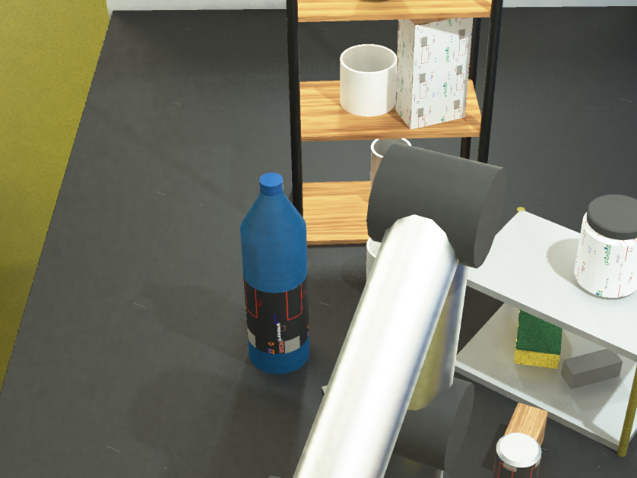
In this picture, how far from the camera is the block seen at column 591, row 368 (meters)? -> 1.61
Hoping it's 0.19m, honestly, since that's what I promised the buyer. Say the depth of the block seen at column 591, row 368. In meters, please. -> 1.61
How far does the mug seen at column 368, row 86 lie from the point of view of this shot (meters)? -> 1.76
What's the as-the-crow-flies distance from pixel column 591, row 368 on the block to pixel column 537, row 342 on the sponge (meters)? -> 0.08
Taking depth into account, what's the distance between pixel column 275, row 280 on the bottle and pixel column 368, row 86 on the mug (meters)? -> 0.38
